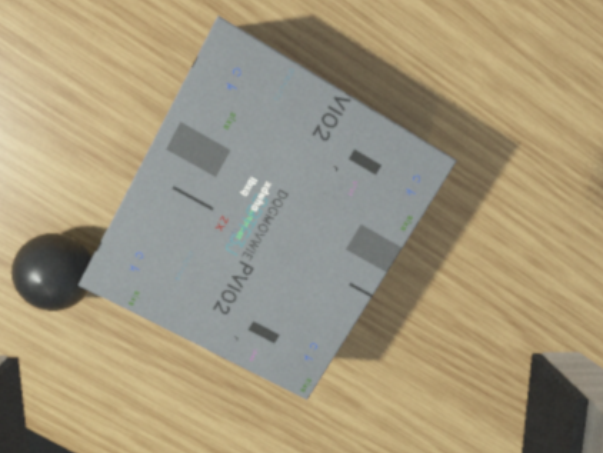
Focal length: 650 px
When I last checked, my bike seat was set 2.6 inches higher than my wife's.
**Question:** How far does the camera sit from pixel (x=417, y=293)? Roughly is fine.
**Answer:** 15 inches

